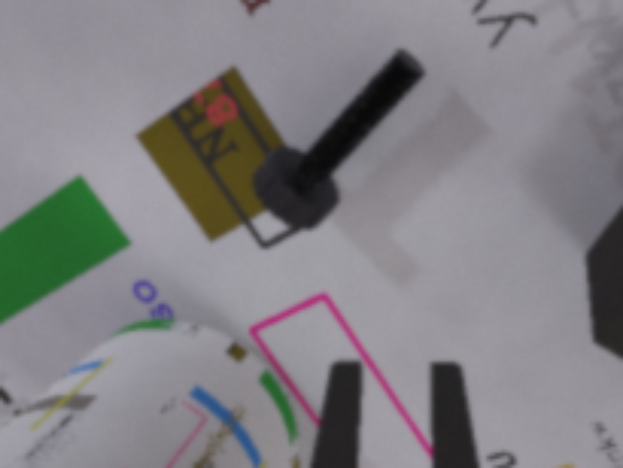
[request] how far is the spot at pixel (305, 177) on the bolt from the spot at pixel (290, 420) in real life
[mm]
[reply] 74 mm
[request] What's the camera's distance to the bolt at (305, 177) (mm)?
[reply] 141 mm
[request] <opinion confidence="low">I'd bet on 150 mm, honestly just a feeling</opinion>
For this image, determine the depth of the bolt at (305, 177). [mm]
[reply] 141 mm
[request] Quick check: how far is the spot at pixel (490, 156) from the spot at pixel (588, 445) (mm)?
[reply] 82 mm
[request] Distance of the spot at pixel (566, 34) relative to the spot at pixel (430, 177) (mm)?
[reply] 43 mm
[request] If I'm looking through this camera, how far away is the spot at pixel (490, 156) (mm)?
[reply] 136 mm
